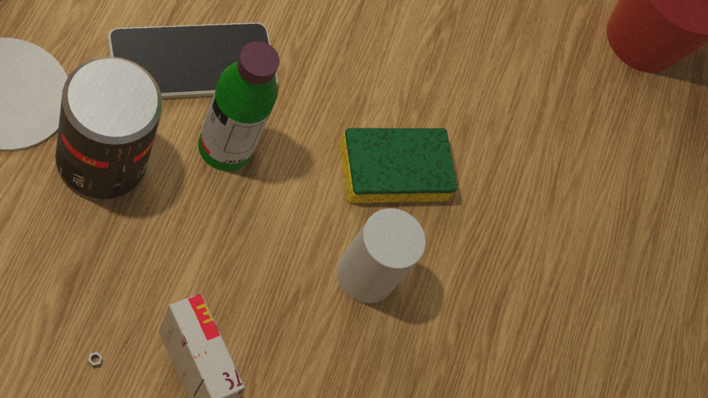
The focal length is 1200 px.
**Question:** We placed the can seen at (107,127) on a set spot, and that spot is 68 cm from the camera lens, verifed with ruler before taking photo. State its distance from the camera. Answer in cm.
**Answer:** 68 cm

